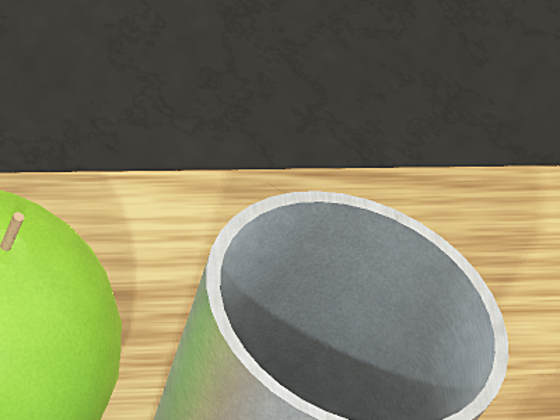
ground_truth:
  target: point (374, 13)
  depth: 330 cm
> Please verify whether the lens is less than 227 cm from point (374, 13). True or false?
False.
